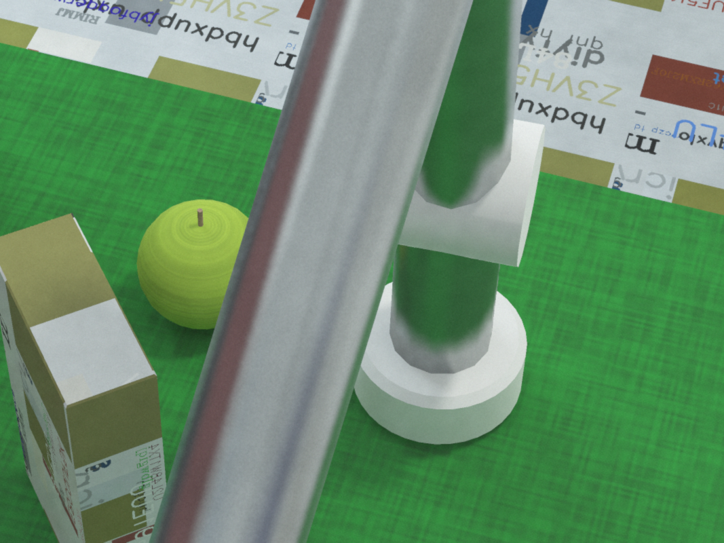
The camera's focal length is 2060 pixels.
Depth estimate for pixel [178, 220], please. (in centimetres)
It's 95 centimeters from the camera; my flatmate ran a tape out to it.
95

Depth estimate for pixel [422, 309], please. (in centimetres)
89.2

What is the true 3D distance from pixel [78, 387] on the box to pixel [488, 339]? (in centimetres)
23.2

